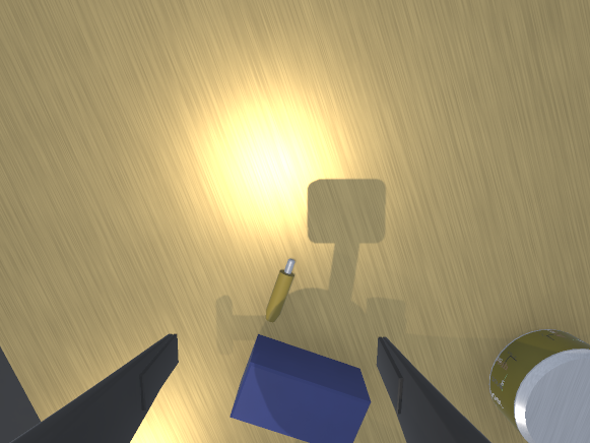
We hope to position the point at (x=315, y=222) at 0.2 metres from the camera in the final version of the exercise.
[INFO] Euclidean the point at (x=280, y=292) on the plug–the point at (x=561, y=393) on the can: 0.206 metres
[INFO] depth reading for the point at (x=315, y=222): 0.21 metres
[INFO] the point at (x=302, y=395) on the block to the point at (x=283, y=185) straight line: 0.147 metres
